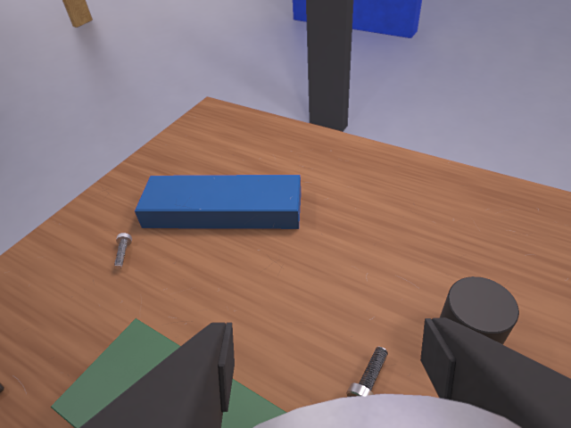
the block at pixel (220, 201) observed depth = 33.3 centimeters
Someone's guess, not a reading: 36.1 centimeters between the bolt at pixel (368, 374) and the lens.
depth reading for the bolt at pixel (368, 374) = 23.9 centimeters
